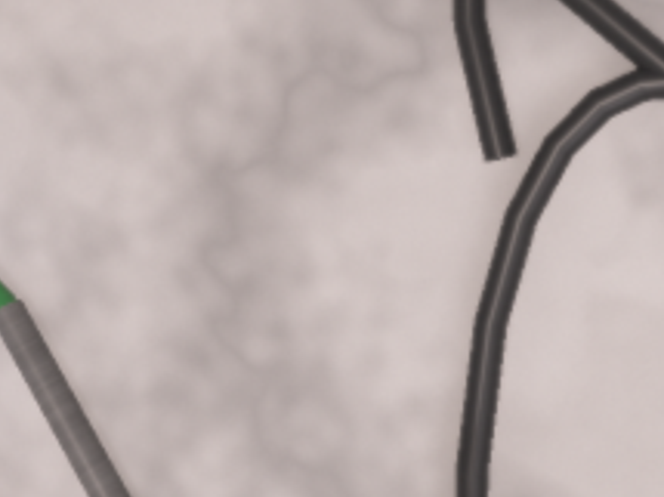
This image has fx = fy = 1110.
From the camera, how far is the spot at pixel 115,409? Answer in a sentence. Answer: It's roughly 23 cm from the lens.
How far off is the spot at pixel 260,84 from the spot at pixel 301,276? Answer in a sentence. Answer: That's roughly 3.8 cm.
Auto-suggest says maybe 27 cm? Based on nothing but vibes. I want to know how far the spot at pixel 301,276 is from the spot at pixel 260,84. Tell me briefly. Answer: Somewhere around 3.8 cm.
